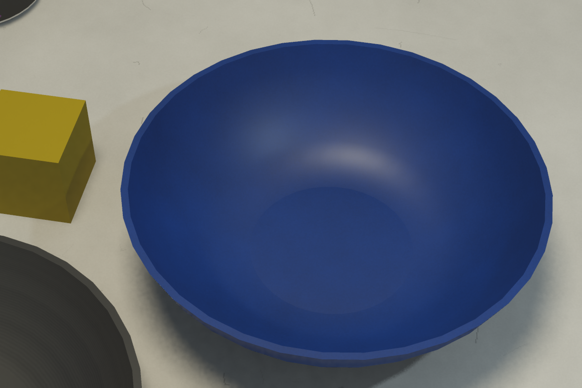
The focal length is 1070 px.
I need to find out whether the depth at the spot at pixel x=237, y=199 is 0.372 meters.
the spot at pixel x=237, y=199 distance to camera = 0.487 meters.
